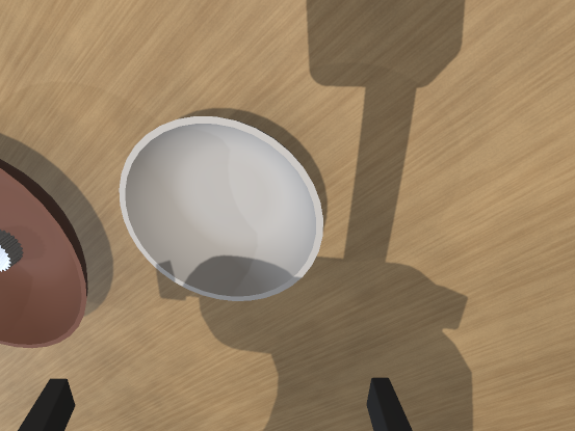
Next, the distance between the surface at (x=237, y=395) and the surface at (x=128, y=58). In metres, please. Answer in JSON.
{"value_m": 0.229}
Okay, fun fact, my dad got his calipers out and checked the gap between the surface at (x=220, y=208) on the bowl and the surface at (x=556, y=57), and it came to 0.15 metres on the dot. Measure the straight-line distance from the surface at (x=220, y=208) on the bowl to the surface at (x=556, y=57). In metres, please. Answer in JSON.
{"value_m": 0.15}
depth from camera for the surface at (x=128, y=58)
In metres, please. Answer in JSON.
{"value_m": 0.175}
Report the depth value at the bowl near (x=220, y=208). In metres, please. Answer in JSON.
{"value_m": 0.203}
